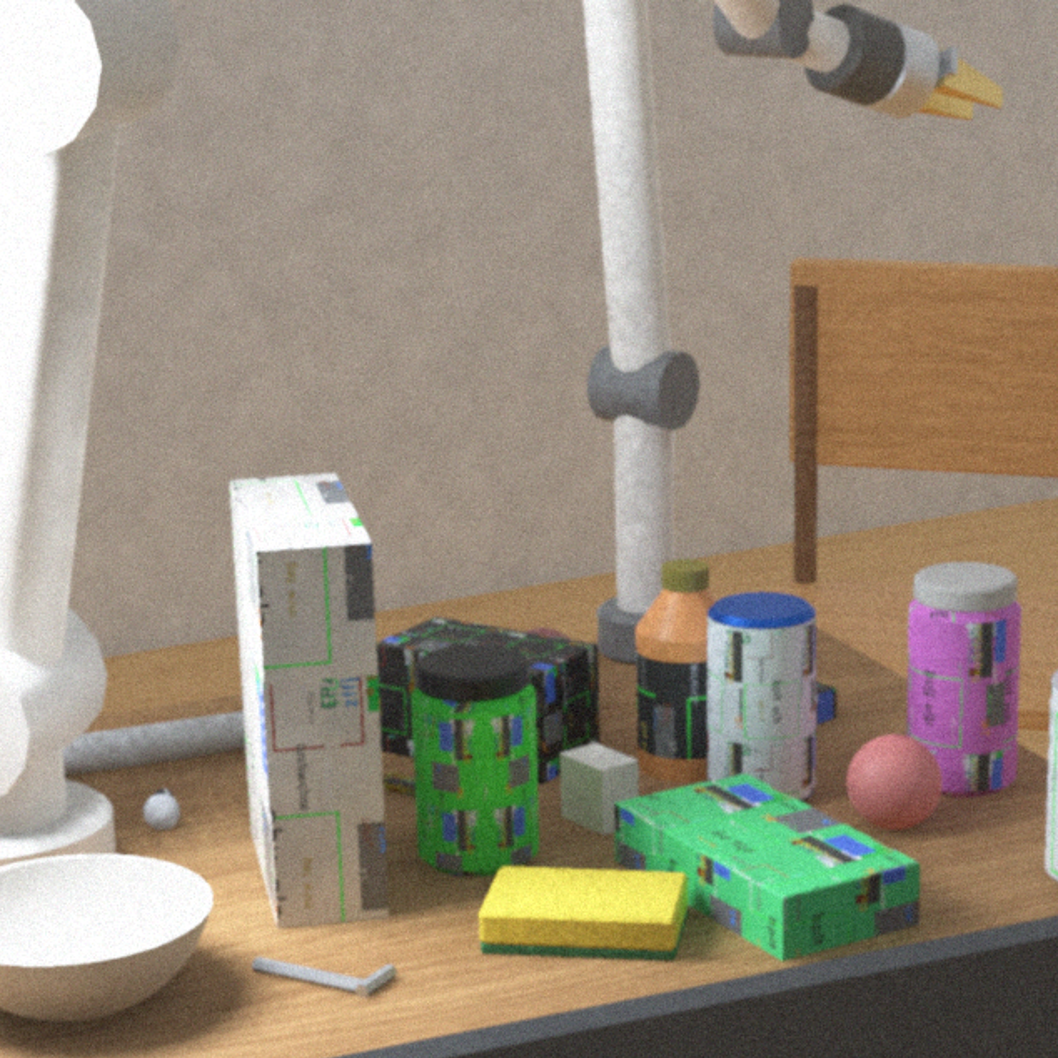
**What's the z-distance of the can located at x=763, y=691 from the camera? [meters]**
1.76

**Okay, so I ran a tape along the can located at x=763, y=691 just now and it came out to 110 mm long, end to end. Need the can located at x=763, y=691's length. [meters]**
0.11

